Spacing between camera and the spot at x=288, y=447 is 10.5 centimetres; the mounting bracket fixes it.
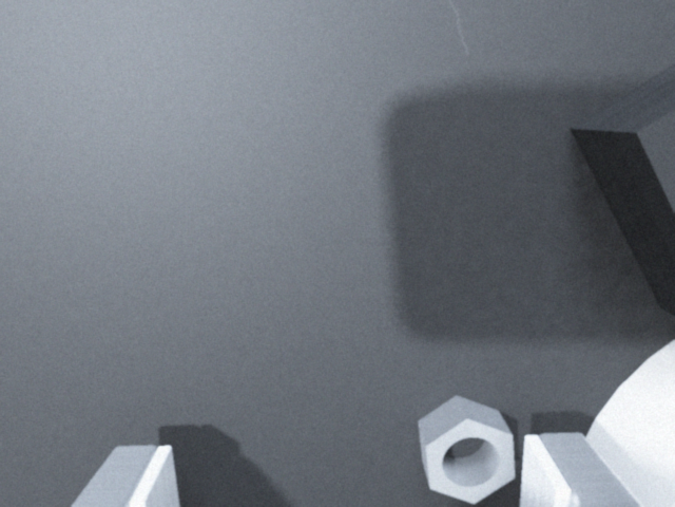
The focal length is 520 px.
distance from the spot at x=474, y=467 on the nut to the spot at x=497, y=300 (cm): 3.4
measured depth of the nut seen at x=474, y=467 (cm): 10.3
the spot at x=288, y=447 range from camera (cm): 10.5
